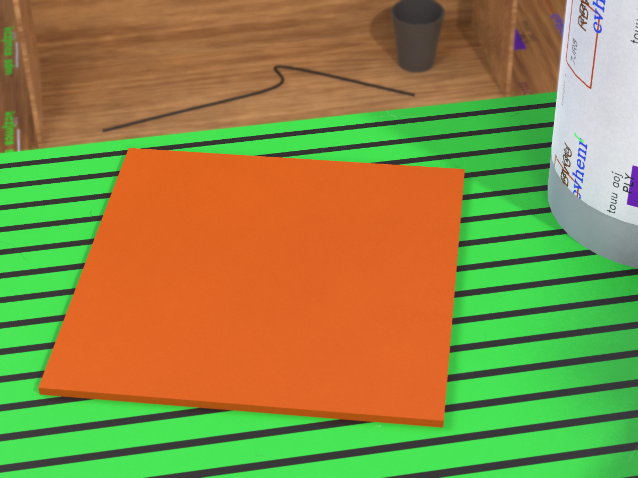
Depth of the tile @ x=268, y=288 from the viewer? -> around 40.1 cm
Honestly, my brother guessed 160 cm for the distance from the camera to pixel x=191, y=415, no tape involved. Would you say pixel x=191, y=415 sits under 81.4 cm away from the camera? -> yes
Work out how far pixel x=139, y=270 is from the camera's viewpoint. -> around 40.8 cm
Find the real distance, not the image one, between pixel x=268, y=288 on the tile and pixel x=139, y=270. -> around 3.7 cm
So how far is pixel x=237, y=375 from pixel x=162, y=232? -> around 6.2 cm
